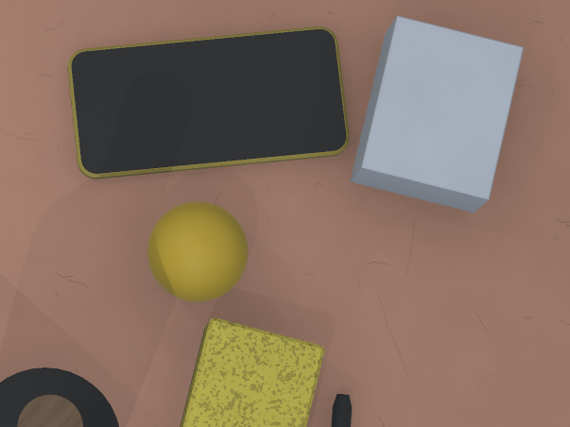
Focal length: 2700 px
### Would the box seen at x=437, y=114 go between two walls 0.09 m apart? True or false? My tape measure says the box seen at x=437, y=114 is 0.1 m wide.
False.

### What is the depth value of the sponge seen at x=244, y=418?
1.94 m.

